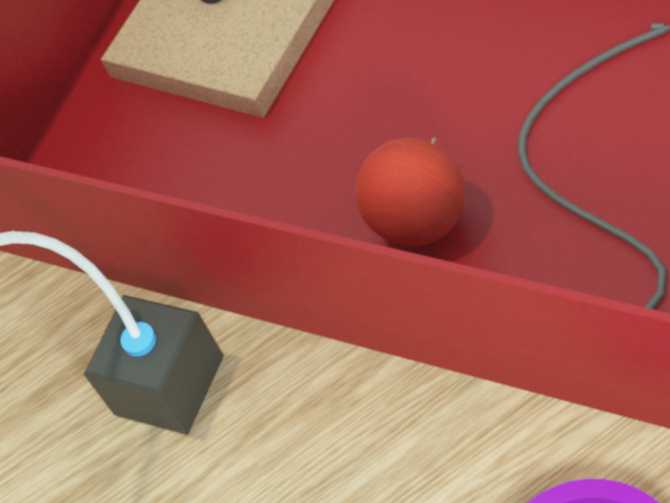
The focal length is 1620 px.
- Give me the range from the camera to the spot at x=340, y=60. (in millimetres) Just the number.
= 1087
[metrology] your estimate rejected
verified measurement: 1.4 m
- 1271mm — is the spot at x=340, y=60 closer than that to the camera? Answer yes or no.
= No
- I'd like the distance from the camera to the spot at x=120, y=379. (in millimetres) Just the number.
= 1191
